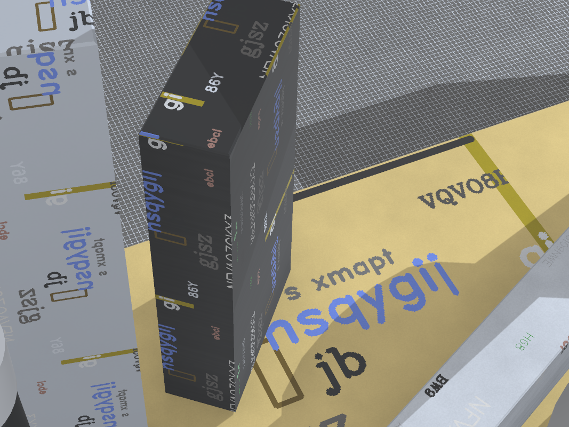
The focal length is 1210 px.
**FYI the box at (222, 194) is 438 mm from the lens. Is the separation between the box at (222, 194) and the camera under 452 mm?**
Yes.

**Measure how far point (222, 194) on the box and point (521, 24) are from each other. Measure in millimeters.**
1604

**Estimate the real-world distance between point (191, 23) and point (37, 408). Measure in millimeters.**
1560

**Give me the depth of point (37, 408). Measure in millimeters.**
432

